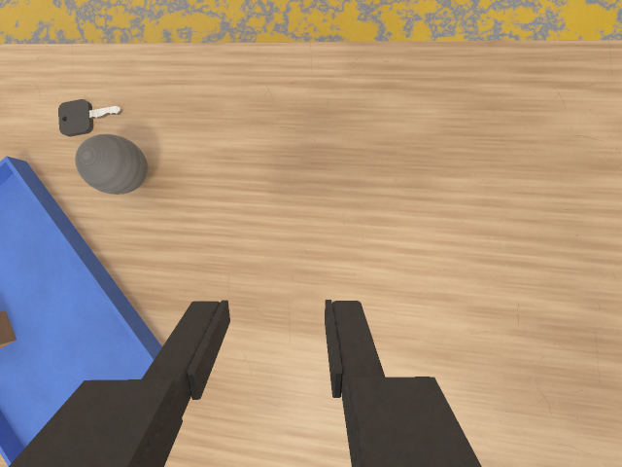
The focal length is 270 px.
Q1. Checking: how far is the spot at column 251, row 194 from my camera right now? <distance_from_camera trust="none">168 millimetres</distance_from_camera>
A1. roughly 192 millimetres

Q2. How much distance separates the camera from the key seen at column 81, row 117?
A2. roughly 205 millimetres

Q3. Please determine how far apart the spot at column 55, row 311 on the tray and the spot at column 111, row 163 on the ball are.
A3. roughly 128 millimetres

